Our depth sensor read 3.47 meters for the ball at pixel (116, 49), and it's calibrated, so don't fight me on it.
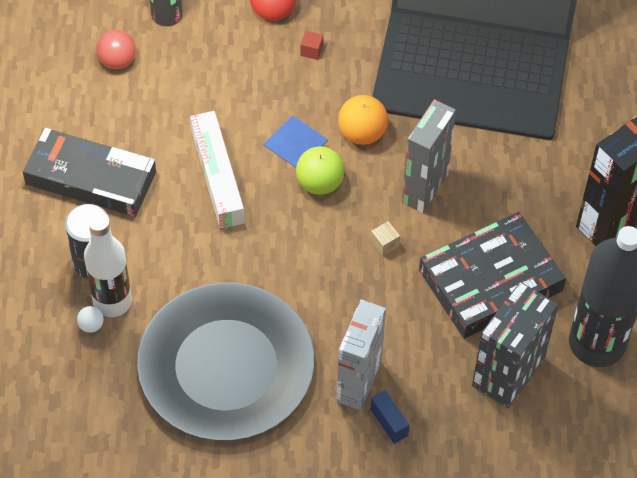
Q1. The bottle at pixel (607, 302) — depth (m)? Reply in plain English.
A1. Relative to the camera, the bottle at pixel (607, 302) sits at a depth of 3.02 meters.

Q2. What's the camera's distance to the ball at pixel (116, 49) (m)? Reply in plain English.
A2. Seen from the camera, the ball at pixel (116, 49) lies at a depth of 3.47 meters.

